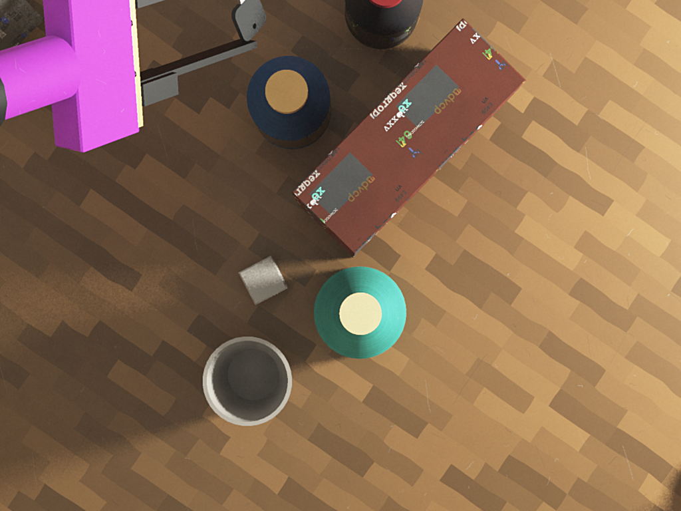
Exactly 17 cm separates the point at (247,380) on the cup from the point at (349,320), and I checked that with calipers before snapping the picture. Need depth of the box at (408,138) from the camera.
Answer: Approx. 140 cm
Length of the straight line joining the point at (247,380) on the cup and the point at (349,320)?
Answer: 17 cm
